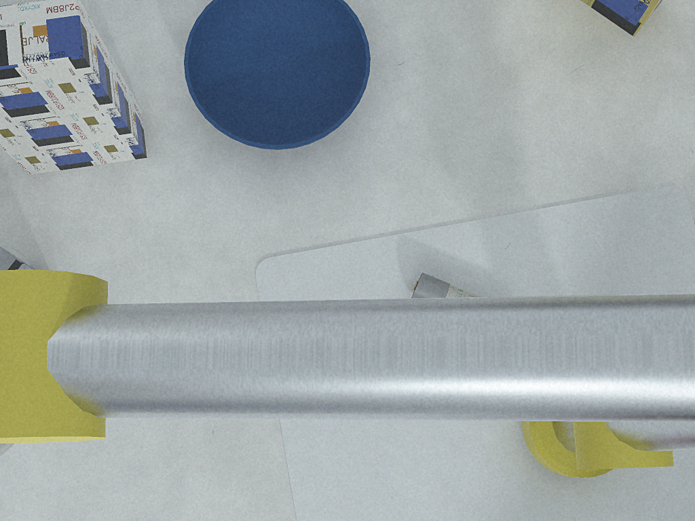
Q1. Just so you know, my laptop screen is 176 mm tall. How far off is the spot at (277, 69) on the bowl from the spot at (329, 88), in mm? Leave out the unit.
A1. 43

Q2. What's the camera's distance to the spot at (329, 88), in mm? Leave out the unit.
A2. 729

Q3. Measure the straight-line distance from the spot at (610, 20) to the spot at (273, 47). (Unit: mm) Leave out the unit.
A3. 262

